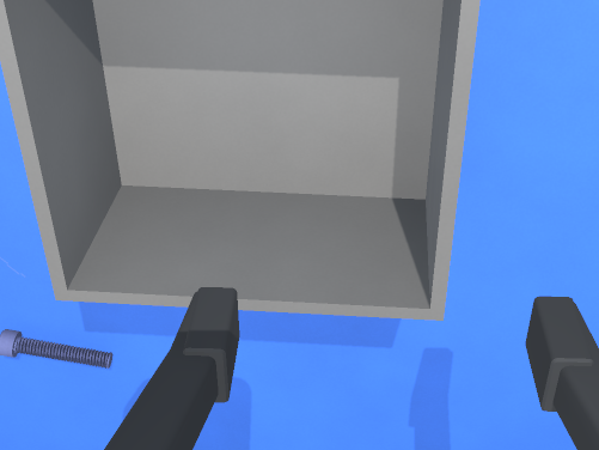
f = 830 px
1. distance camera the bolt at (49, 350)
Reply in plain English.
Close to 298 mm.
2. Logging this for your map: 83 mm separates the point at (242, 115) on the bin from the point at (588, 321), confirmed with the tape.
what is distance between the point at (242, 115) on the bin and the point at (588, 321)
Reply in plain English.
83 mm, going by the figure you gave.
